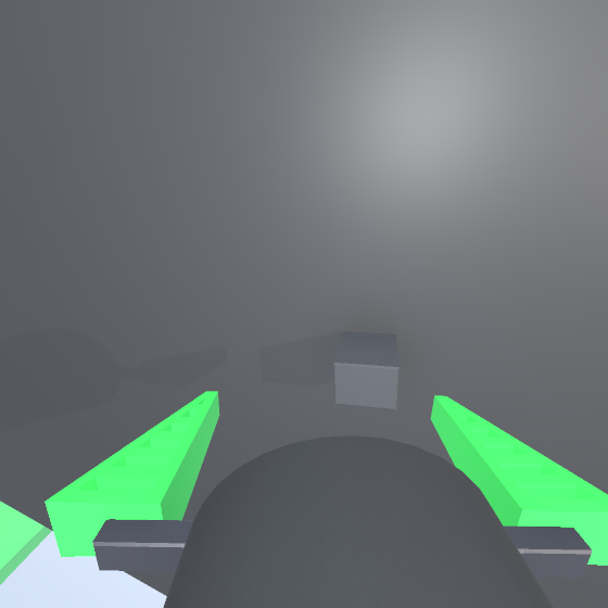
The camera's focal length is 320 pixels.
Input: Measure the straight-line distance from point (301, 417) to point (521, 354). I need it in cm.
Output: The straight-line distance between point (301, 417) and point (521, 354) is 16.2 cm.
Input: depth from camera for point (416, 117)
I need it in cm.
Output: Point (416, 117) sits 17.3 cm from the camera.
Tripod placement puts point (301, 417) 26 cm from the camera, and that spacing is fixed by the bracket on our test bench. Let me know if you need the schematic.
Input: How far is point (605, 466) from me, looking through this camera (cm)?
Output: The distance between the lens and point (605, 466) is 21.7 cm.
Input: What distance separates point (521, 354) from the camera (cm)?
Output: The z-distance from the camera to point (521, 354) is 20.4 cm.
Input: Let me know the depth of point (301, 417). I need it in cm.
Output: The distance from the camera to point (301, 417) is 26 cm.
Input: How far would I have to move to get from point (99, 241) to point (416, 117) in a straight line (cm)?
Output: A string stretched from point (99, 241) to point (416, 117) would measure 23.5 cm.
